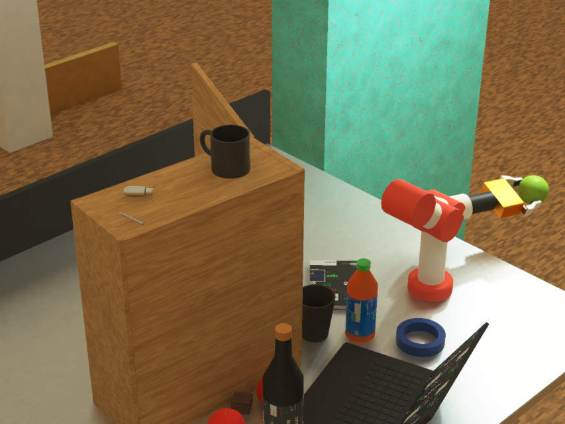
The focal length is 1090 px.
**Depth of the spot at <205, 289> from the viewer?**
roughly 2.04 metres

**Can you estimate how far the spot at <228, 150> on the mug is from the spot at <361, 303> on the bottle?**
roughly 0.52 metres

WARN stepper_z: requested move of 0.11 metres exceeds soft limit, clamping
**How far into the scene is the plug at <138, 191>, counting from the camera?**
roughly 1.98 metres

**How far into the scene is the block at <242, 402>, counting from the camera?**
roughly 2.19 metres

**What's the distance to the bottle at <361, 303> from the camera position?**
roughly 2.34 metres

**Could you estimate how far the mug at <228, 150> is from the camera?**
roughly 2.02 metres

